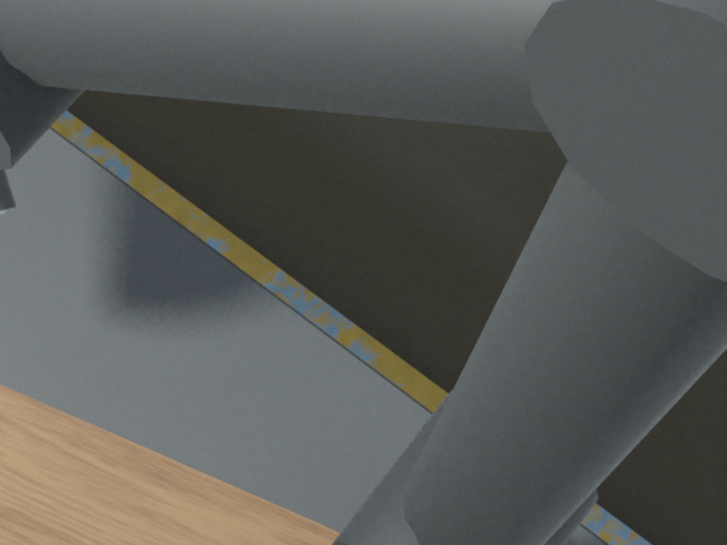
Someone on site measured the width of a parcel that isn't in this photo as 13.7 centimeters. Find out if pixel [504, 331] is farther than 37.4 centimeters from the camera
Yes

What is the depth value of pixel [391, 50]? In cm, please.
Seen from the camera, pixel [391, 50] lies at a depth of 38.5 centimeters.

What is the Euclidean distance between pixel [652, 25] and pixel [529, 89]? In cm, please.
Measured point to point, pixel [652, 25] and pixel [529, 89] are 6.7 centimeters apart.

